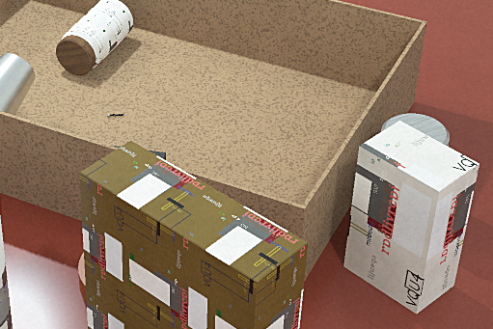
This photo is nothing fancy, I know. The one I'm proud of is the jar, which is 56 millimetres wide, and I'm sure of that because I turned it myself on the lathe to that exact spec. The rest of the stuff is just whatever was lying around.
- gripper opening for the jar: 56 millimetres
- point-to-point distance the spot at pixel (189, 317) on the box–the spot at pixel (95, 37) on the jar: 699 millimetres
